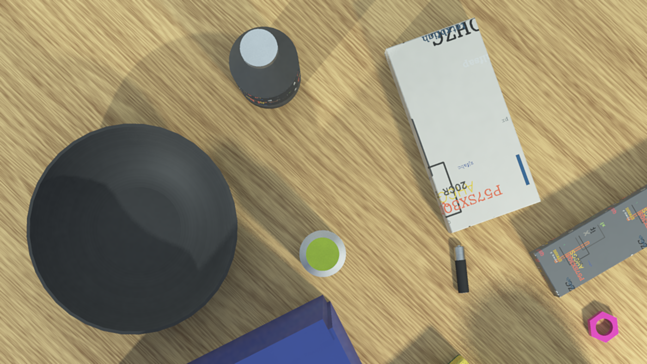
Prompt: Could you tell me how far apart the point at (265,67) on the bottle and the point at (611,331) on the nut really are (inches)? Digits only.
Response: 17.4

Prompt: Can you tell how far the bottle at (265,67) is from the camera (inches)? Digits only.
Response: 45.9

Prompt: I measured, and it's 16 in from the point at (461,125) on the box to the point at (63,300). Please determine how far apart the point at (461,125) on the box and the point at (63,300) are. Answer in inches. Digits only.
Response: 16

